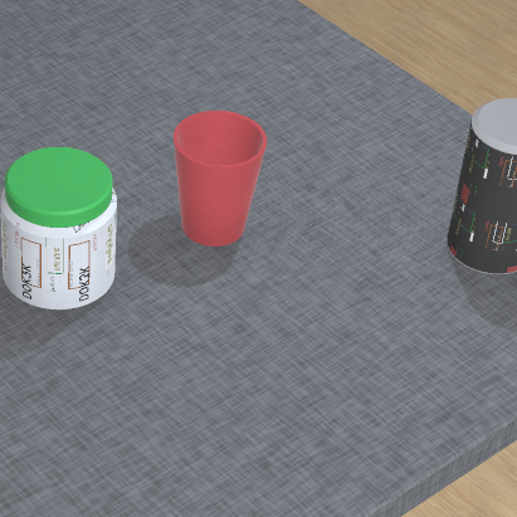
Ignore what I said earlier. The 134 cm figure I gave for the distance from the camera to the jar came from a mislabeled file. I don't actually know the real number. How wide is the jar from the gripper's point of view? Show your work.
Distance from the camera ≈ 120.0 cm
Edge pixels: (1, 228), (115, 228)
Span in pixels = 115 − 1 = 114 px
Focal length ≈ 1680 px
True span = distance from the camera × span in pixels ÷ focal length = 120.0 × 114 ÷ 1680 = 8.1 cm
